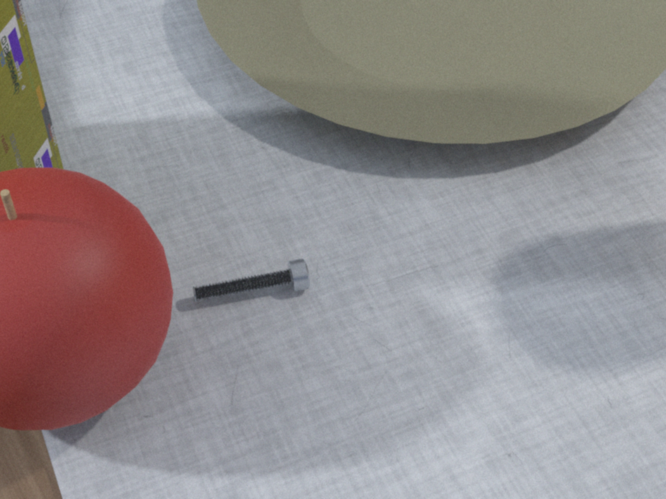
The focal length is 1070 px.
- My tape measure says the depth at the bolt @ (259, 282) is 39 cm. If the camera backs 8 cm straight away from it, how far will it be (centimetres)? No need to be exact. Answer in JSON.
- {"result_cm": 47}
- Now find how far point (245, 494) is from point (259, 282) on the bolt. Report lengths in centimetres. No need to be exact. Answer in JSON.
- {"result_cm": 8}
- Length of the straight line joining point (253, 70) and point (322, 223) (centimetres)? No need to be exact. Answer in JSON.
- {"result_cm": 8}
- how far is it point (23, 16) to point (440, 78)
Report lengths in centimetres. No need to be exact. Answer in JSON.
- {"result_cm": 18}
